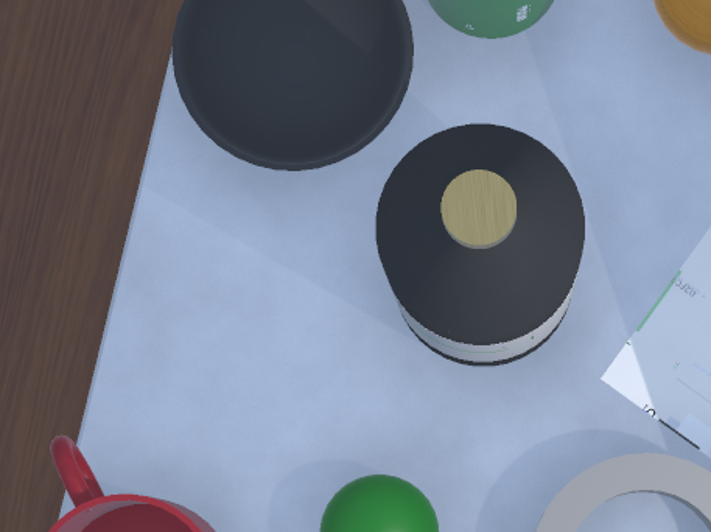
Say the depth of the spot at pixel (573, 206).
1.38 meters.

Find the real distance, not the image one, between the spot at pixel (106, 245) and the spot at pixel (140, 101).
0.11 meters.

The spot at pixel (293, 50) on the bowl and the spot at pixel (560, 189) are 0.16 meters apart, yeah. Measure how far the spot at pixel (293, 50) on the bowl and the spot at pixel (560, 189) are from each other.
0.16 meters.

